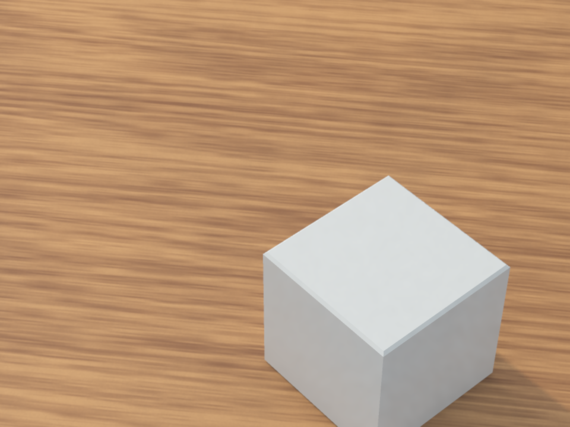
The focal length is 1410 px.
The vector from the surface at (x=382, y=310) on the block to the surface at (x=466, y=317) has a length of 1 inch.
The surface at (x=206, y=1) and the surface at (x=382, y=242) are 8 inches apart.
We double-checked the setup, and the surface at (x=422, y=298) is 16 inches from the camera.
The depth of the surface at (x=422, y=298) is 16 inches.
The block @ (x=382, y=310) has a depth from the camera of 16 inches.
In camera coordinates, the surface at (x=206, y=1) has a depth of 23 inches.
